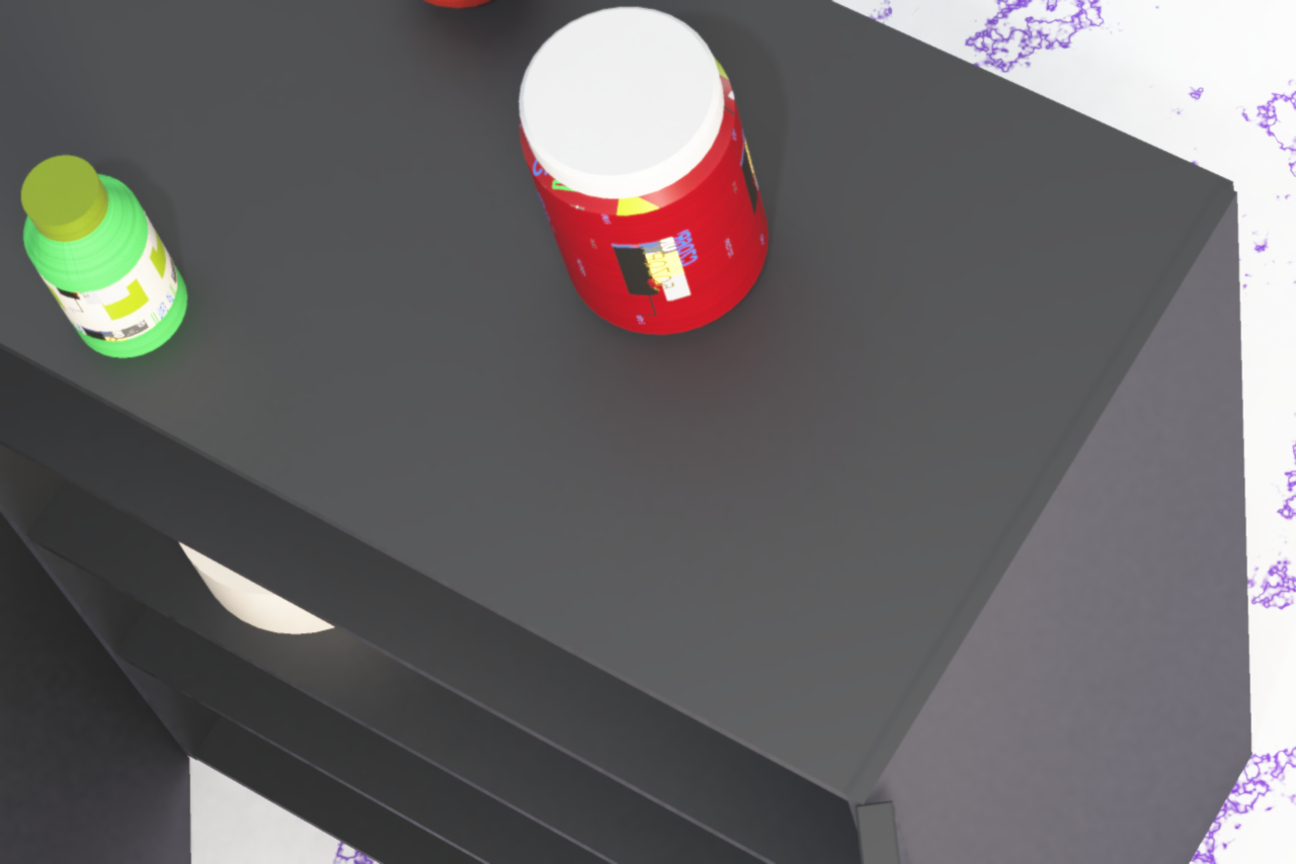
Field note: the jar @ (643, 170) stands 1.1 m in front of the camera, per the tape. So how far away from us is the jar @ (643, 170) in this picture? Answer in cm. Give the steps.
Depth ≈ 110.0 cm (your figure)
So the depth is 110.0 cm.
